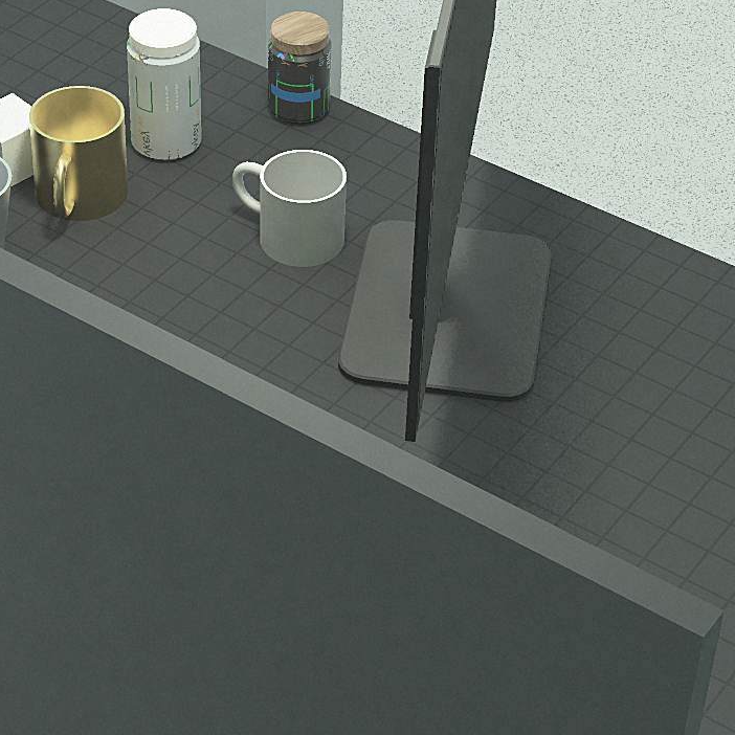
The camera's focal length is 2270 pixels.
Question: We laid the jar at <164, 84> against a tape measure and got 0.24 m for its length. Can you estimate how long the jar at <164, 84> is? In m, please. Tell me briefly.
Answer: According to the information above, 0.24 m.

